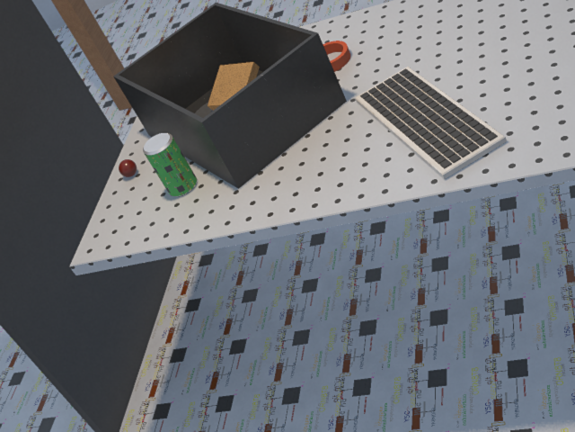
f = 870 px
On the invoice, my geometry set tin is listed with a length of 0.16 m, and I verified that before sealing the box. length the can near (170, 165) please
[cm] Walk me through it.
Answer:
Distance ≈ 177.2 cm
Edges: (153, 137), (188, 193)
Apparent size = √((188 - 153)² + (193 - 137)²) = 66 px
True size = distance × apparent size / focal length = 177.2 × 66 / 870 = 13.4 cm
